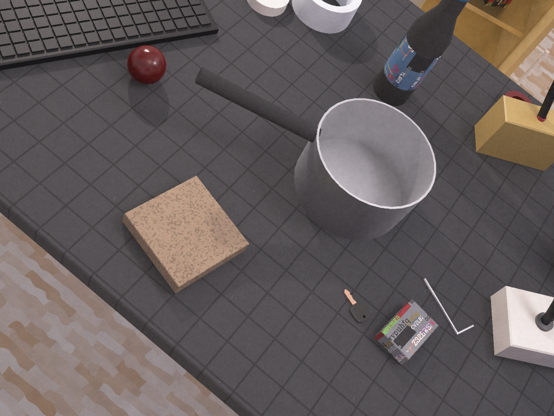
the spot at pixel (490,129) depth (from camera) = 45.1 inches
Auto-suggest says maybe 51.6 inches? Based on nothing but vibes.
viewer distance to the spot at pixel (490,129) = 45.1 inches
